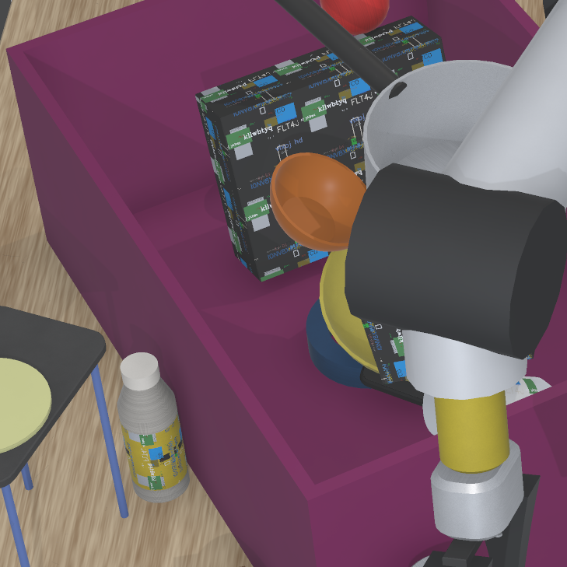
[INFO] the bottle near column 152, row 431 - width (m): 0.05
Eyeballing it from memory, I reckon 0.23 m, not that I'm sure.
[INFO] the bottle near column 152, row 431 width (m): 0.05
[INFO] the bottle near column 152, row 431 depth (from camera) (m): 2.23
